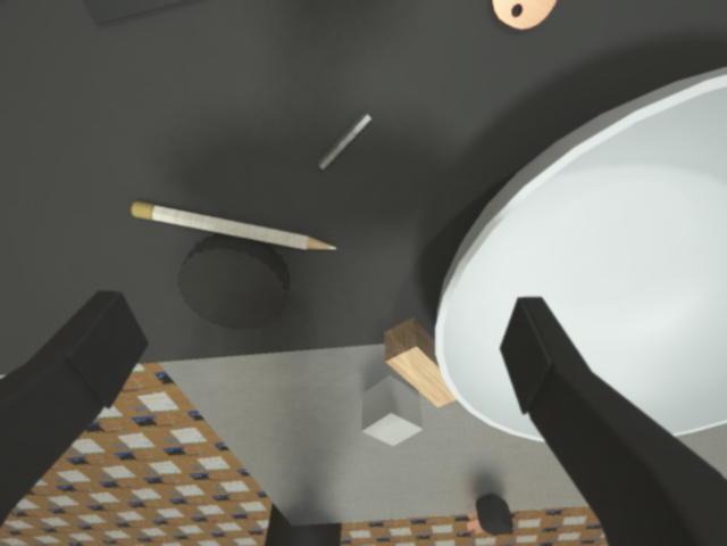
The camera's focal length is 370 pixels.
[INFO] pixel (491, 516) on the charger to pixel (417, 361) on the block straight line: 24.5 cm.
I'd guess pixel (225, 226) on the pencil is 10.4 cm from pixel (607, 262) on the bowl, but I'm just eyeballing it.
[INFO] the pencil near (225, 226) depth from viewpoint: 17.7 cm.
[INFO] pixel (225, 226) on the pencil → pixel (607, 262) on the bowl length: 19.1 cm.
